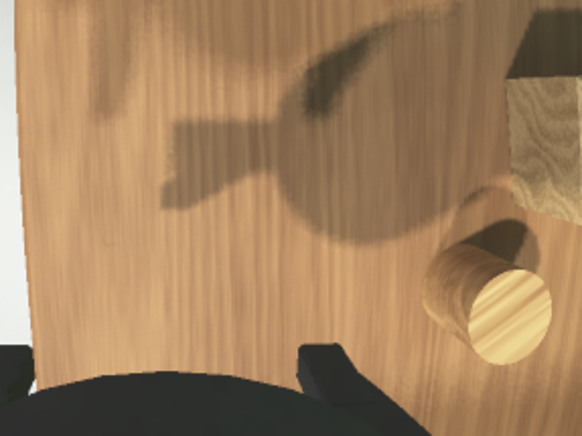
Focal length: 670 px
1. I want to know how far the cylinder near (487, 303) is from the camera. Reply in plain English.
The depth is 216 mm.
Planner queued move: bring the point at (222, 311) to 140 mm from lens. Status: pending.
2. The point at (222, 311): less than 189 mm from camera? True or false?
false
